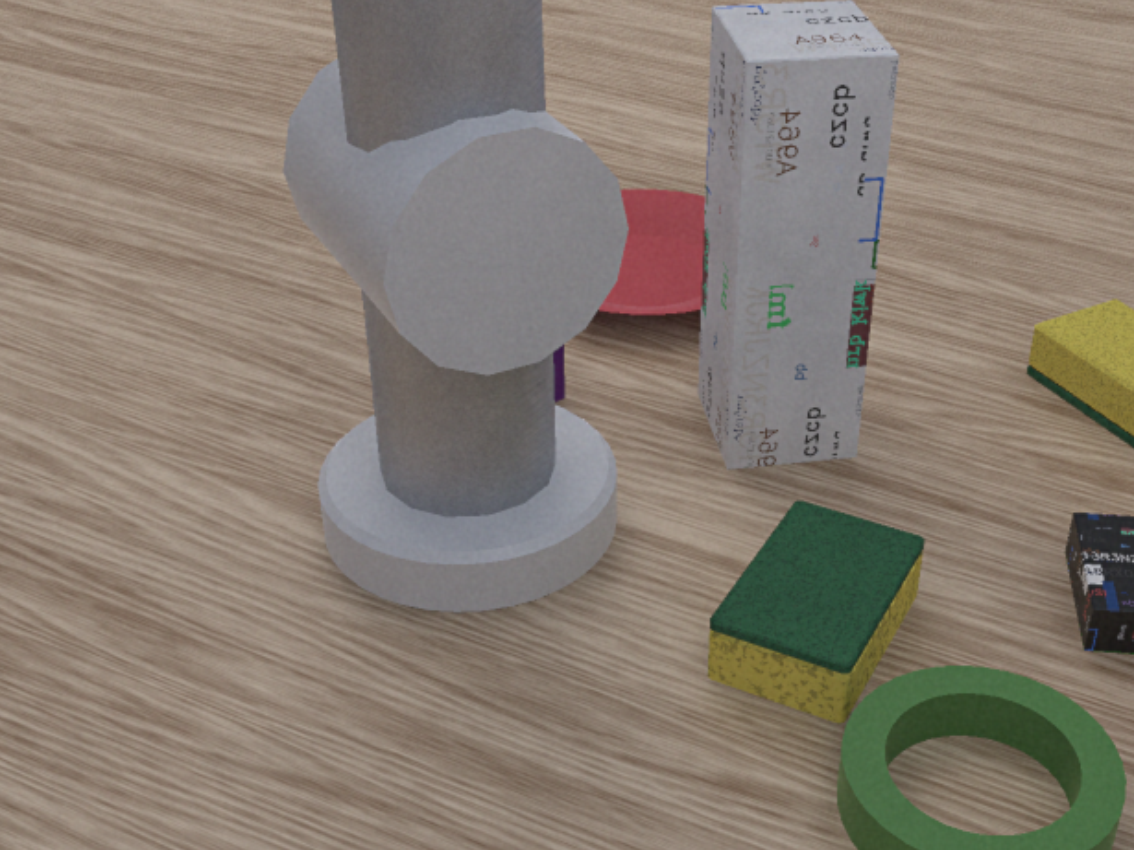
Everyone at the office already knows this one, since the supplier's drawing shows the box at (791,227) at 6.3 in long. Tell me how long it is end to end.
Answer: 6.3 in.
